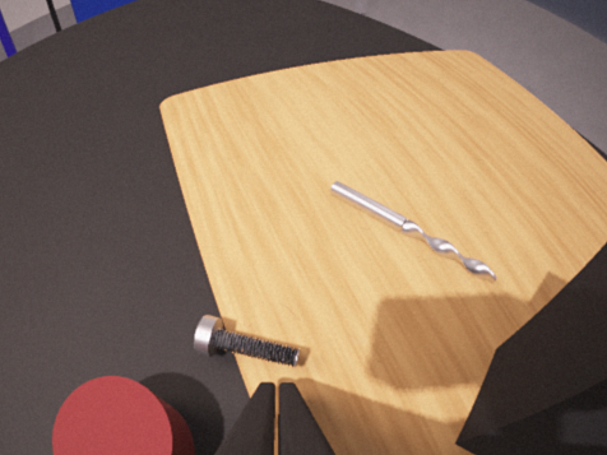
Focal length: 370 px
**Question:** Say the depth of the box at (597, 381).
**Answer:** It's 53 millimetres away.

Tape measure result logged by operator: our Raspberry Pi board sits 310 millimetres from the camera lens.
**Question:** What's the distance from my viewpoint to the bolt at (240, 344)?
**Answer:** I'd estimate 128 millimetres.

